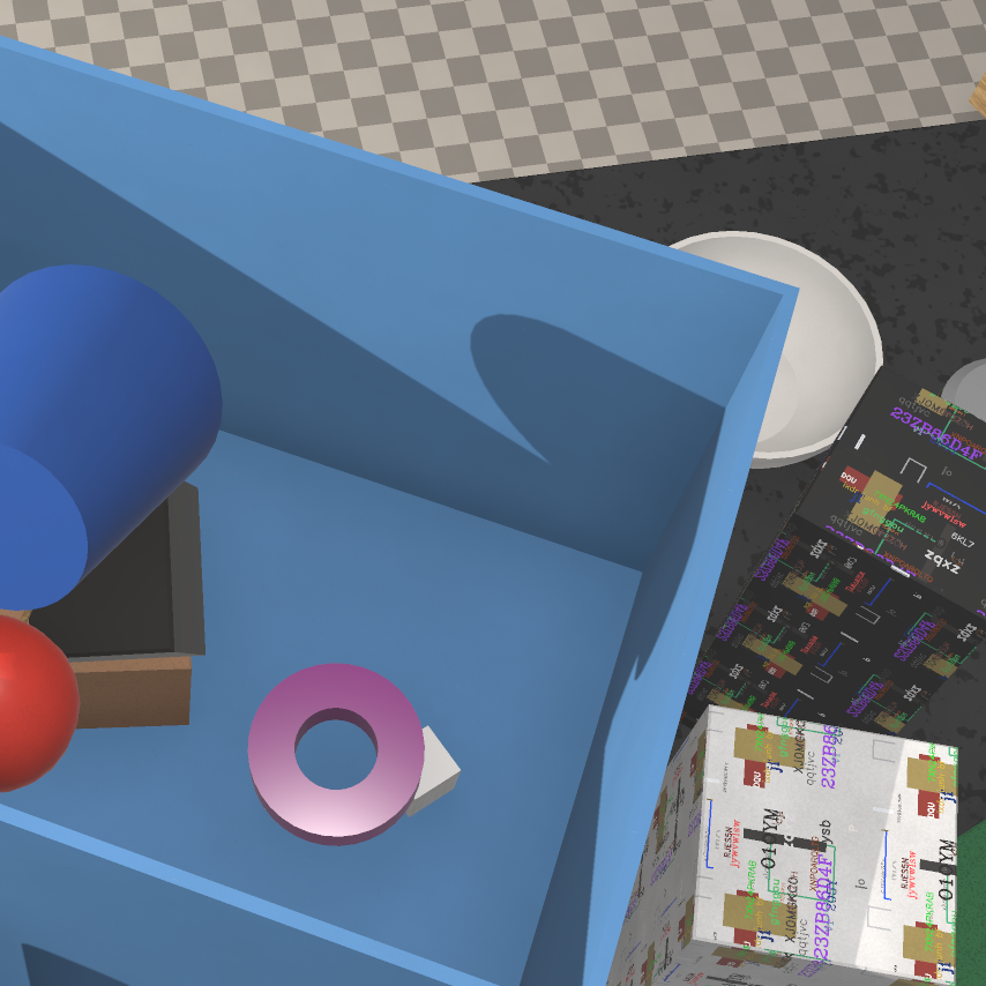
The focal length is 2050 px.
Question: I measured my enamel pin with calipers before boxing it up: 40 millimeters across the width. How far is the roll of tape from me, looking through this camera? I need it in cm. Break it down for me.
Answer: Physical size ~ 6.7 cm
Endpoints: (248, 754), (424, 754)
Size in pixels = 424 - 248 = 176 px
Distance from the camera = focal length * physical size / size in pixels = 2050 * 6.7 / 176 = 78.0 cm
